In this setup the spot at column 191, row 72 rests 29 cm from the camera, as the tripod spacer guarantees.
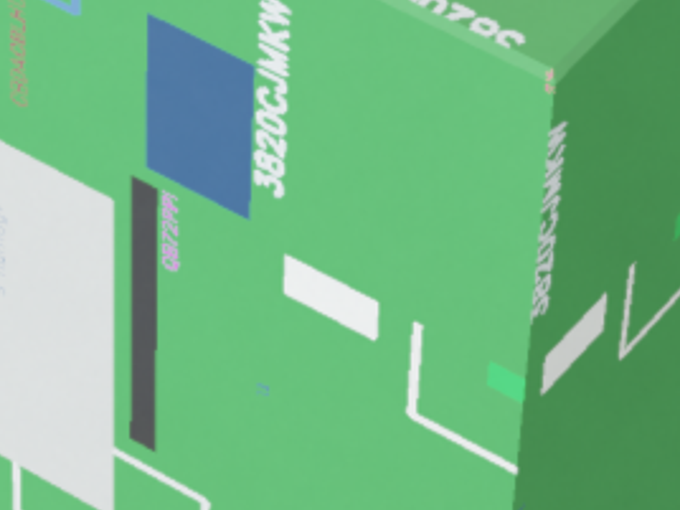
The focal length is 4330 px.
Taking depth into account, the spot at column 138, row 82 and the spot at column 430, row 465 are 3 cm apart.
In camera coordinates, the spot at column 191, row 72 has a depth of 29 cm.
